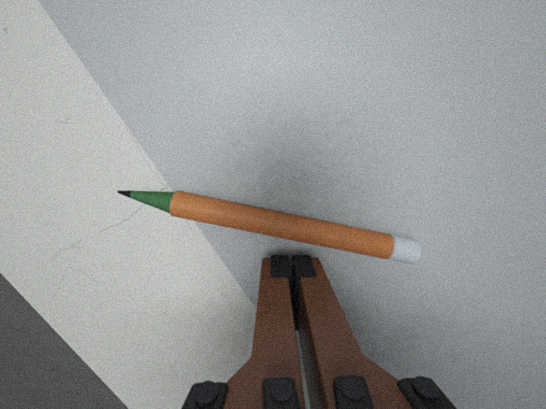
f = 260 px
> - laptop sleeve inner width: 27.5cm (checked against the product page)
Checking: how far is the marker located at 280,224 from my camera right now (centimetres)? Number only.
10.4
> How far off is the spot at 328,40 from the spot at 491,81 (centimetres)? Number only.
6.4
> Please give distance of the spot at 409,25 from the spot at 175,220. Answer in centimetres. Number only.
11.9
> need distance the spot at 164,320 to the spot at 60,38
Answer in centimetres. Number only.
12.9
